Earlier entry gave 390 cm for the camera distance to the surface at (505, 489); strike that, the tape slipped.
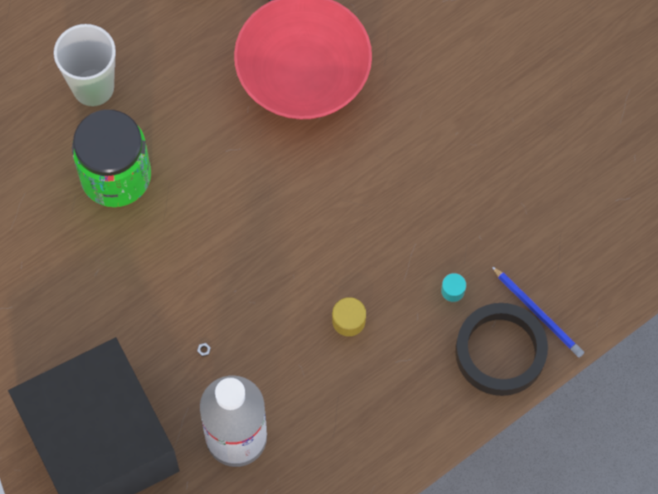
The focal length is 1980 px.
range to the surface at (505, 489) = 282 cm
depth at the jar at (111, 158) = 217 cm
